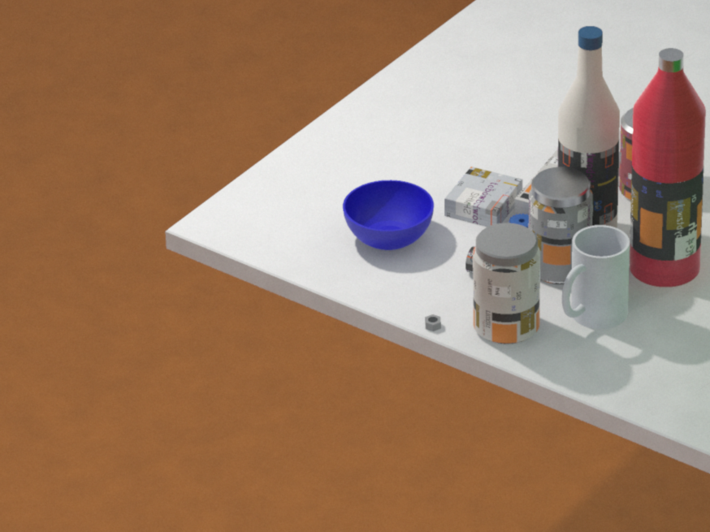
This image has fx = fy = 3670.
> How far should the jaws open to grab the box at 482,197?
~0.08 m
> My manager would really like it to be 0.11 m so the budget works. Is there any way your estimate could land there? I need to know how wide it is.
~0.08 m
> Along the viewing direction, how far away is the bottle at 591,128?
~4.49 m
